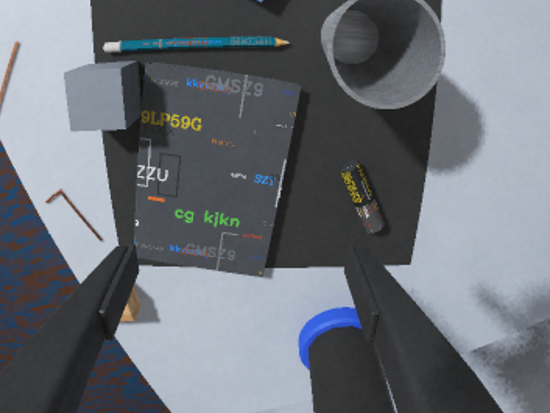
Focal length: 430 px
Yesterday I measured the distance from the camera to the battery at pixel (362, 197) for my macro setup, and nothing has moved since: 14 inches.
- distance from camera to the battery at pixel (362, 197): 14 inches
